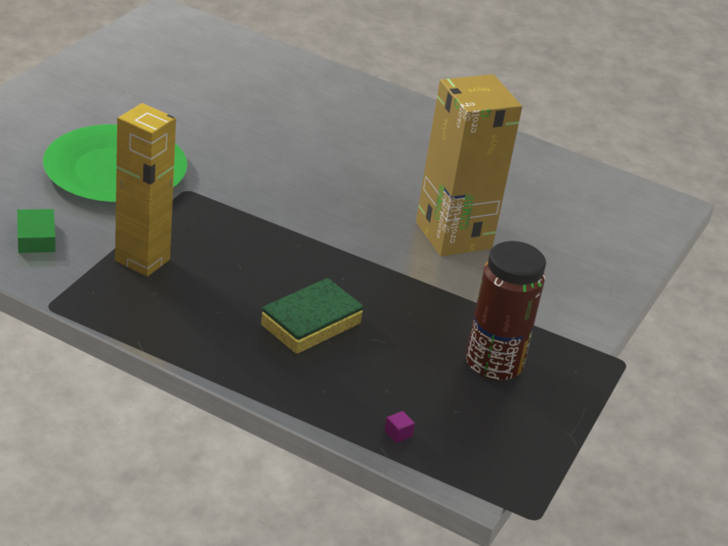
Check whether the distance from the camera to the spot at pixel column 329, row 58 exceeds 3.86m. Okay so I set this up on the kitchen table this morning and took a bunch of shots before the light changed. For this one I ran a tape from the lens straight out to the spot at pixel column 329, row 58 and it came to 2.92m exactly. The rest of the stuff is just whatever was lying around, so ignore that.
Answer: No.
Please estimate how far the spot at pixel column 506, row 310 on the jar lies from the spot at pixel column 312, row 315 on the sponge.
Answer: 0.16m.
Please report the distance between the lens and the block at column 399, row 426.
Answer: 1.06m.
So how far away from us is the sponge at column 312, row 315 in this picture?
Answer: 1.15m.
